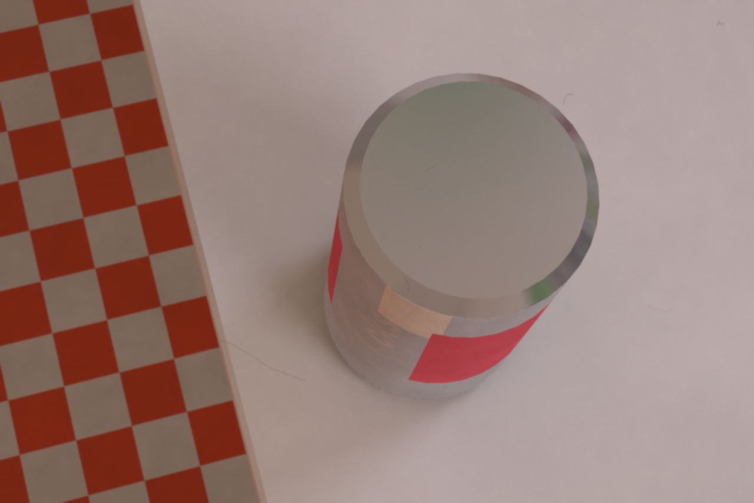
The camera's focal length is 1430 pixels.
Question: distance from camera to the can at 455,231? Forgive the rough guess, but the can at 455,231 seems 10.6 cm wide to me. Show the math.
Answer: True span ~ 6.4 cm
Edges: (349, 154), (543, 310)
Span in the image = sqrt((543 - 349)**2 + (310 - 154)**2) = 249 px
Distance = focal length * true span / span in the image = 1430 * 6.4 / 249 = 36.8 cm
